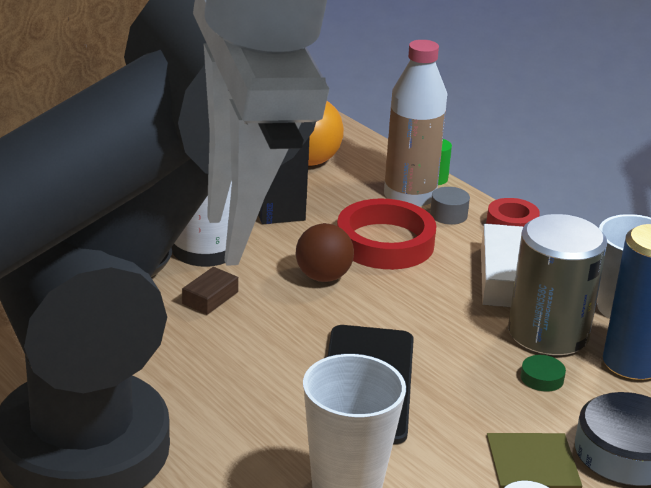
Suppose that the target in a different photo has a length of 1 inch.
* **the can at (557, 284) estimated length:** 5 inches.
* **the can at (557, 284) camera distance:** 47 inches.
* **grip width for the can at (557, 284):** 3 inches.
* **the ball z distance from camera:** 51 inches.
